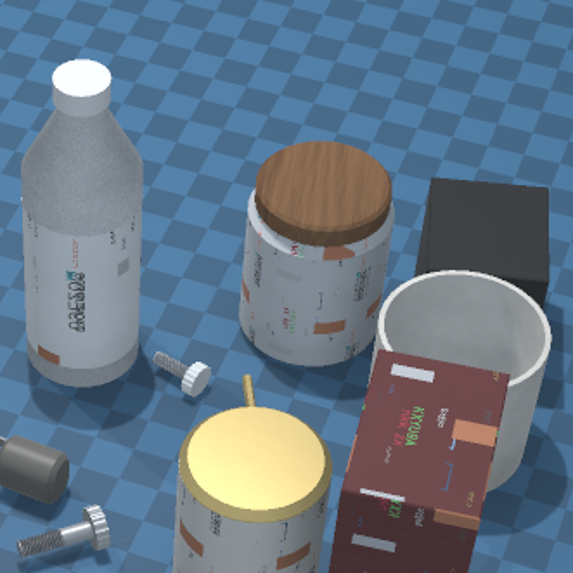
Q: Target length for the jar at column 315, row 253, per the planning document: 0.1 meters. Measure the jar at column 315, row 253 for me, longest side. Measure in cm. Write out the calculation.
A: Distance from the camera ≈ 111.8 cm
Edge pixels: (304, 363), (328, 143)
Size in pixels = √((328 − 304)² + (363 − 143)²) = 221 px
Focal length ≈ 1990 px
Actual size = distance from the camera × size in pixels ÷ focal length = 111.8 × 221 ÷ 1990 = 12.4 cm
